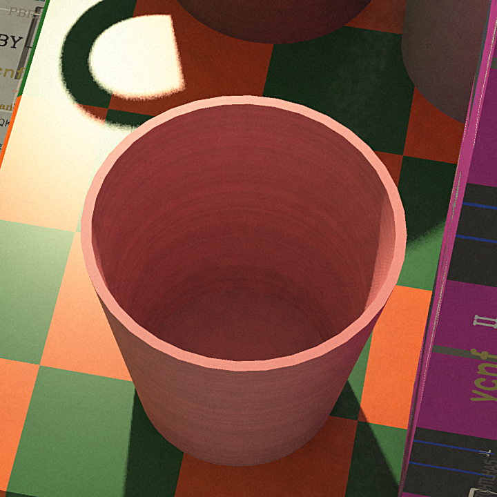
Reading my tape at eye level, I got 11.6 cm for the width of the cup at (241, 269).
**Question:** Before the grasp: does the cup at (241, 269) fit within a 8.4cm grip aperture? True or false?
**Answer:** False

